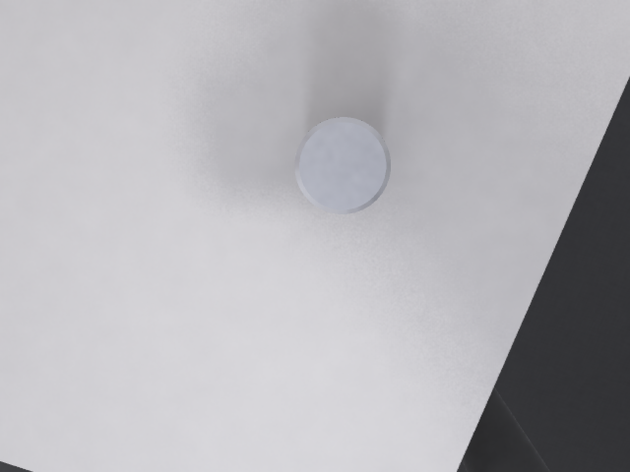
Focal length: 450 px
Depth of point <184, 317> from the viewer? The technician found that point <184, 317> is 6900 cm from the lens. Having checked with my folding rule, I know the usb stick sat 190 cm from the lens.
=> I think there's been a mix-up: it looks like 48.8 cm, not 6900 cm.
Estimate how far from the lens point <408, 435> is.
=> About 49.9 cm.
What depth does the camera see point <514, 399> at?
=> About 120.1 cm.
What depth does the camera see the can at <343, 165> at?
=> Its depth is about 34 cm.
